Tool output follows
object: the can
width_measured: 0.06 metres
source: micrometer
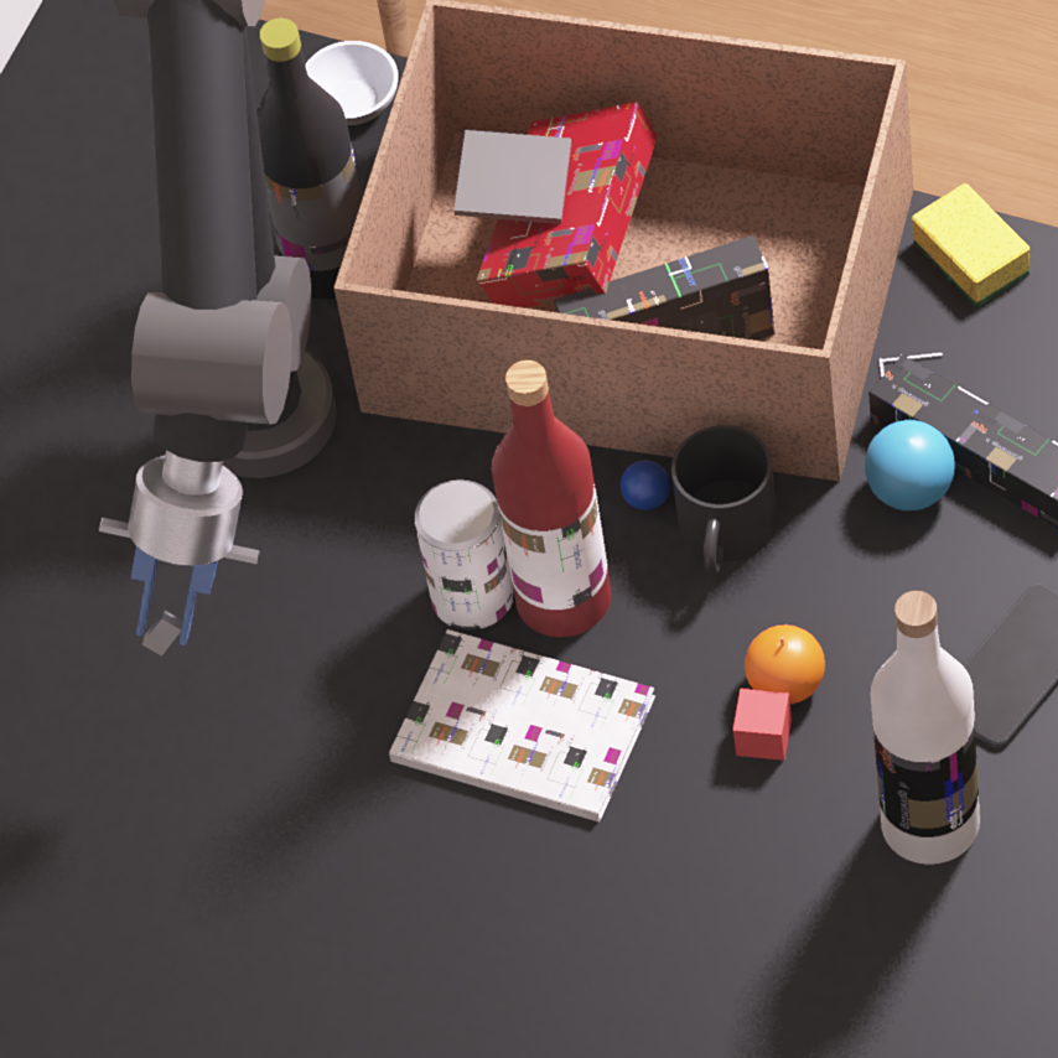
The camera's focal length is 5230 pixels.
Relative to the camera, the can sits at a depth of 3.83 metres.
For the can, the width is 0.06 metres.
